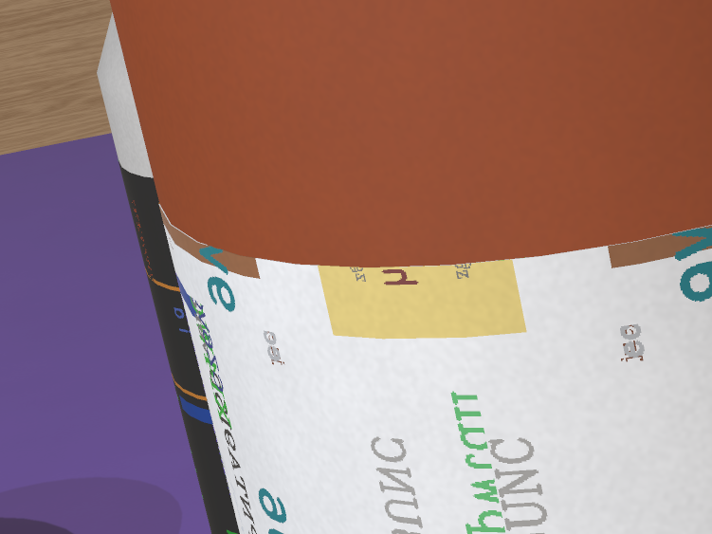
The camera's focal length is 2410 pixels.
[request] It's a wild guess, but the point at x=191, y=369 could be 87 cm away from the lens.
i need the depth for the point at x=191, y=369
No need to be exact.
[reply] Close to 45 cm.
